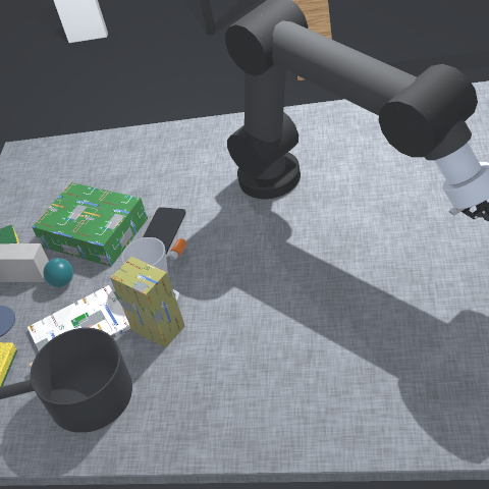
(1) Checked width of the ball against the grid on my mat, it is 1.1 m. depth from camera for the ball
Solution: Approx. 1.68 m.
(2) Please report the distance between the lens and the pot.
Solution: Approx. 1.53 m.
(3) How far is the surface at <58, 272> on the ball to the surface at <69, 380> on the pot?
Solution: Approx. 0.25 m.
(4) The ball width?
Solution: It looks closer to 0.06 m, so I'd double-check that 1.1 m.
